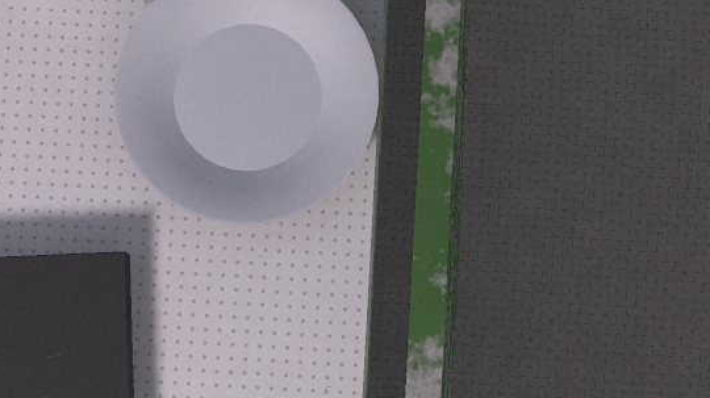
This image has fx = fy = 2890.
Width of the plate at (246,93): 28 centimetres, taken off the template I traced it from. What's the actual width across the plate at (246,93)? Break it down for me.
Real span ≈ 28.0 cm (as stated)
There's nothing to calculate: the width is 28.0 cm.
